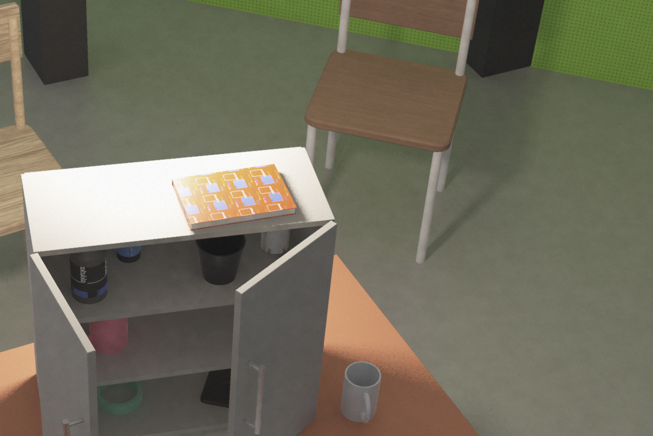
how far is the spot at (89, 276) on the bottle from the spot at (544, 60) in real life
Approx. 10.3 ft.
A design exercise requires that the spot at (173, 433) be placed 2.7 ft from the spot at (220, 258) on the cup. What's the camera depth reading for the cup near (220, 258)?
Approx. 7.9 ft.
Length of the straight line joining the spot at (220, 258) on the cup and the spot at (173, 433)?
Approx. 1.4 ft.
